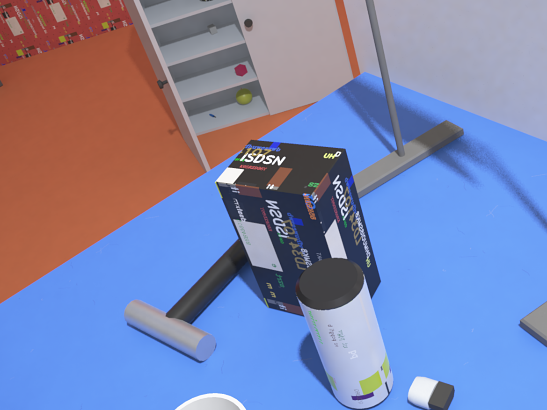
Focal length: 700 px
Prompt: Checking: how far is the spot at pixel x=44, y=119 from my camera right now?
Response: Roughly 297.6 cm from the viewpoint.

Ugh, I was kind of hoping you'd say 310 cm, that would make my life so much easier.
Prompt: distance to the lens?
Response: It's about 297.6 cm away.

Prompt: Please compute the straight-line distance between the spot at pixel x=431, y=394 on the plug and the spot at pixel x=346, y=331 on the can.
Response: Around 10.1 cm, point to point.

